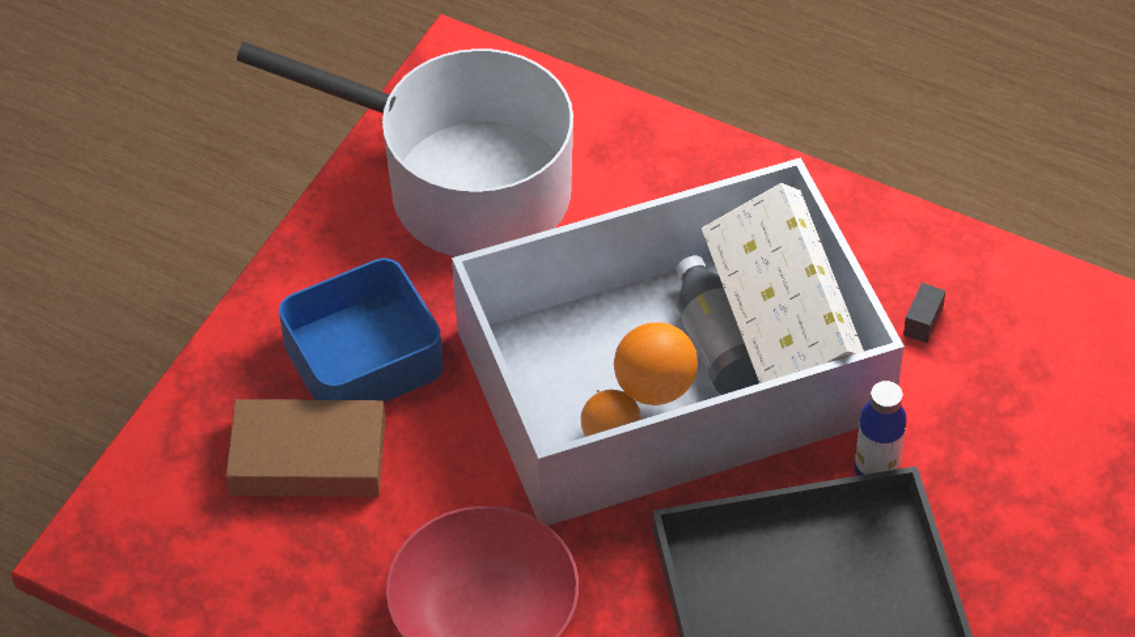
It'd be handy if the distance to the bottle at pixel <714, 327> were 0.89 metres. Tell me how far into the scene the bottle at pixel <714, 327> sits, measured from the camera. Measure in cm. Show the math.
Real size ≈ 5.0 cm
Endpoints: (688, 333), (734, 316)
Size in pixels = sqrt((734 - 688)^2 + (333 - 316)^2) = 49 px
Focal length ≈ 2770 px
Distance = focal length * real size / size in pixels = 2770 * 5.0 / 49 = 282.7 cm
